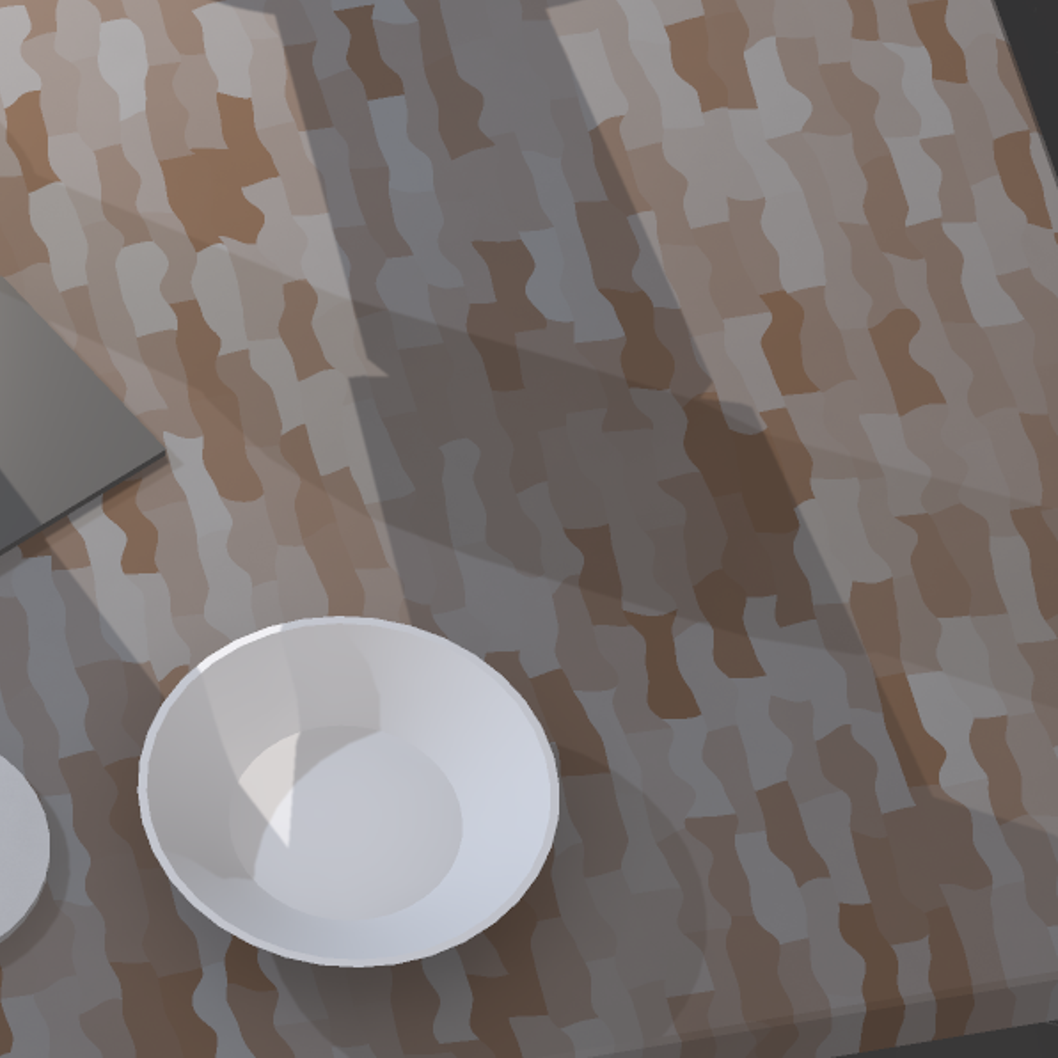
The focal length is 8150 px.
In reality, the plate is 0.14 m wide.
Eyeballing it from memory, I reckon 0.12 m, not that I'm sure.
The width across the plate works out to 0.14 m.
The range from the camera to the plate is 2.74 m.
